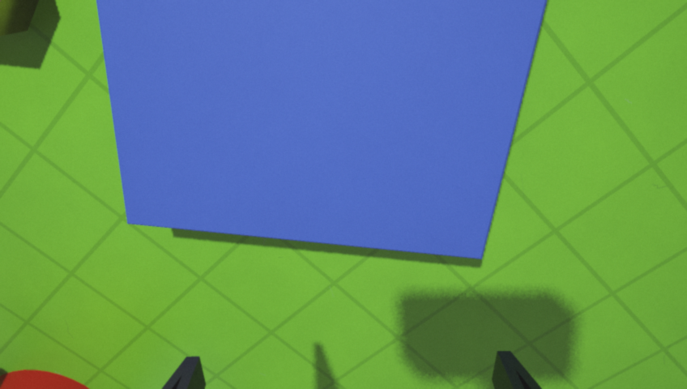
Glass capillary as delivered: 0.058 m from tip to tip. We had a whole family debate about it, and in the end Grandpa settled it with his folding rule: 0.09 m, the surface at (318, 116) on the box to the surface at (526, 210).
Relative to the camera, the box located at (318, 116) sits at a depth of 0.138 m.
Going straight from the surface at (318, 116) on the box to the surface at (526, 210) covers 0.09 m.
